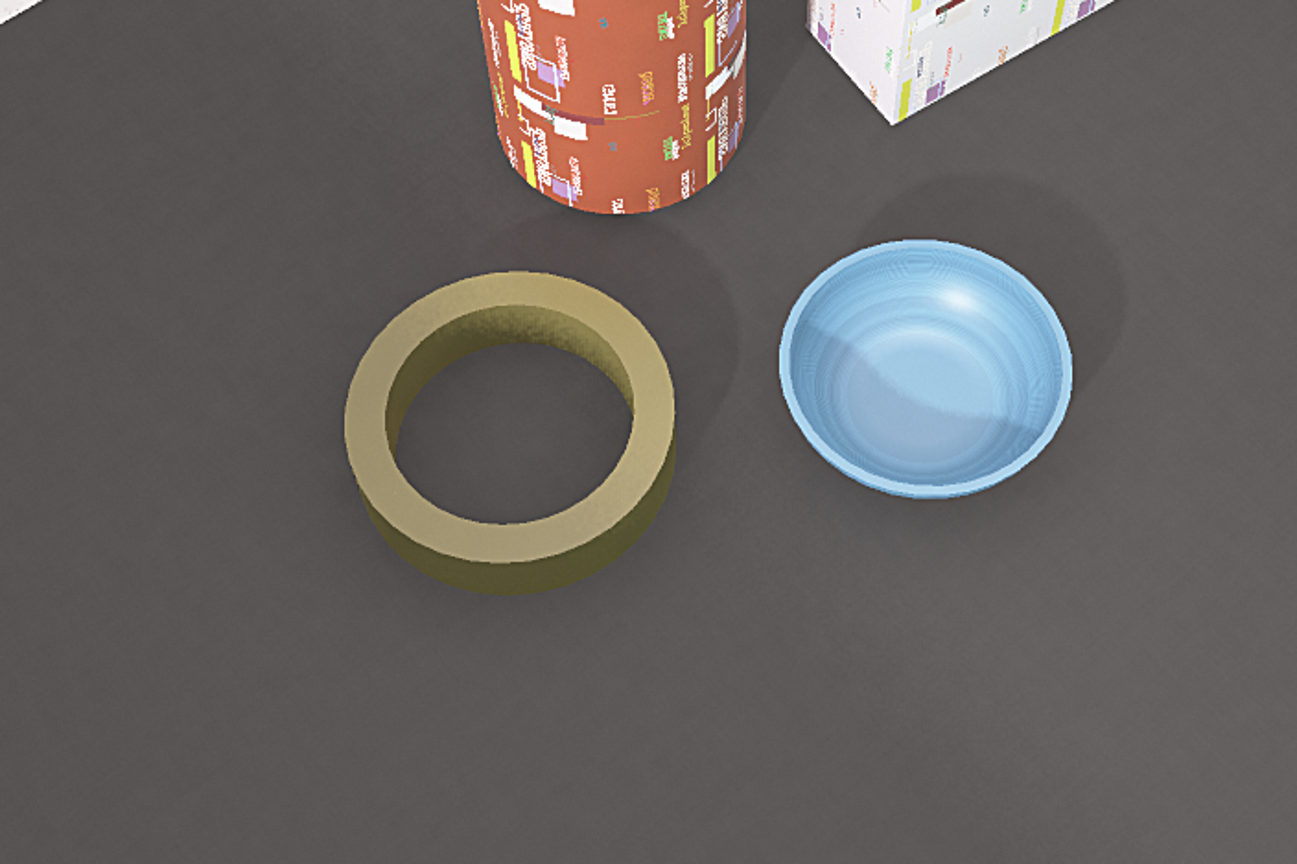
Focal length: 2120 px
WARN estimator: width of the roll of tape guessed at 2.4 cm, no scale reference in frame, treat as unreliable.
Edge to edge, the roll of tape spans 10 cm.
